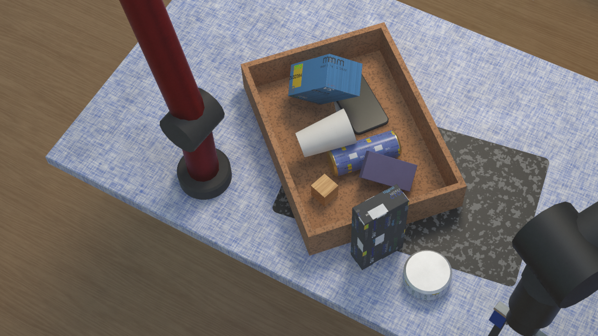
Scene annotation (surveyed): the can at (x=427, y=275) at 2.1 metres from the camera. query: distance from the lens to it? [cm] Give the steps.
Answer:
Distance from the camera = 210.0 cm (your figure)
Answer: 210.0 cm
